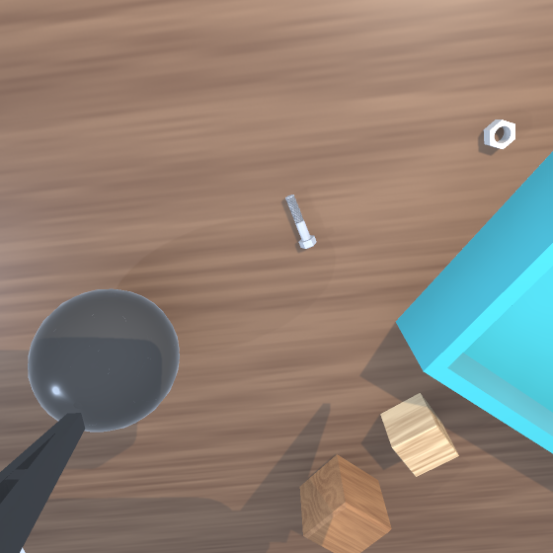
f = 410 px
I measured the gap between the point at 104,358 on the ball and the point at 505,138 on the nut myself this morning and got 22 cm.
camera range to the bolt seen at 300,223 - 21.7 cm
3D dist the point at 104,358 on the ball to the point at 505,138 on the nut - 22 cm
